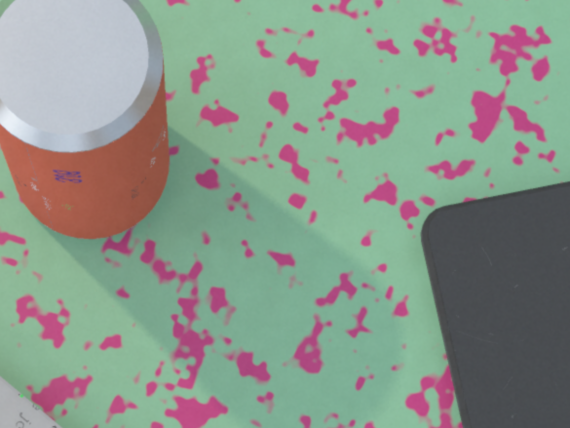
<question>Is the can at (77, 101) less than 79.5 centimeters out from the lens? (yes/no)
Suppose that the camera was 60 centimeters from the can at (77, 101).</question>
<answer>Yes.</answer>
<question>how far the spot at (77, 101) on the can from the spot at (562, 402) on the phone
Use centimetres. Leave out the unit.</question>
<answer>20.3</answer>
